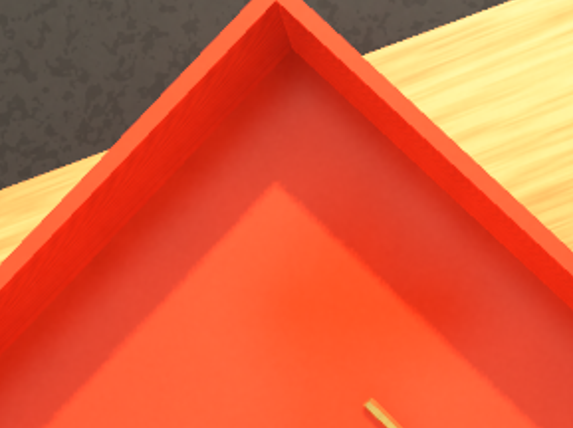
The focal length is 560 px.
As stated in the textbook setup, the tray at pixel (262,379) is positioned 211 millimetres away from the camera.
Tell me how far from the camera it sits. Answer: 211 millimetres, as you mentioned.
